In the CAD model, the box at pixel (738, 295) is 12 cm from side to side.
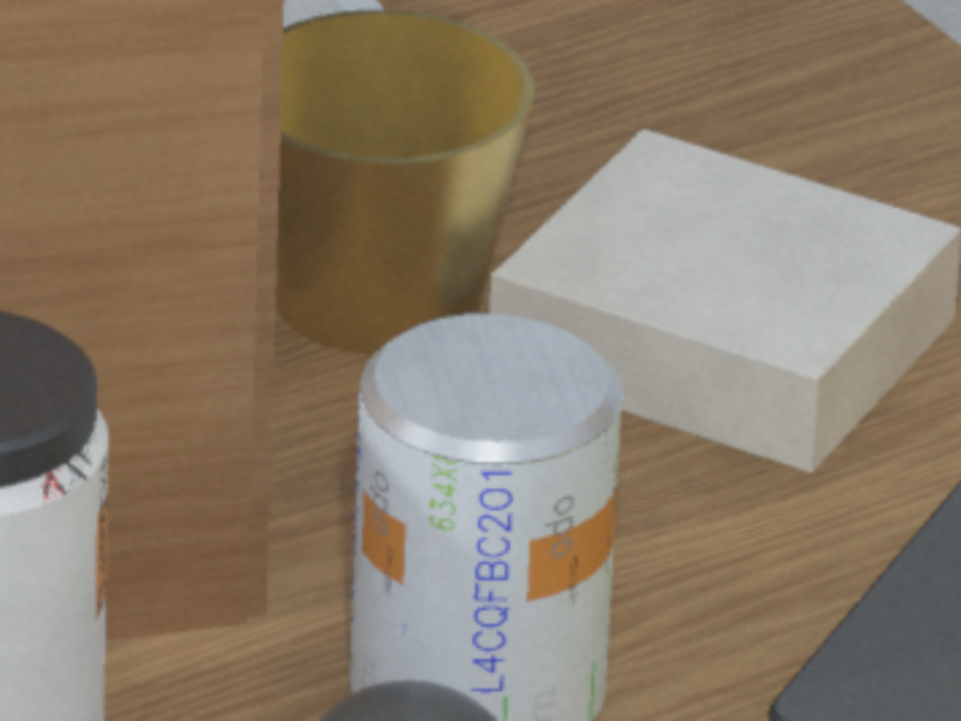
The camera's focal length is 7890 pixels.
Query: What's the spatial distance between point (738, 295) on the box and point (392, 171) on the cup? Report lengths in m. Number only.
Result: 0.11
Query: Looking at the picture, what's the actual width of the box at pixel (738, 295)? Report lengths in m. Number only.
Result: 0.12
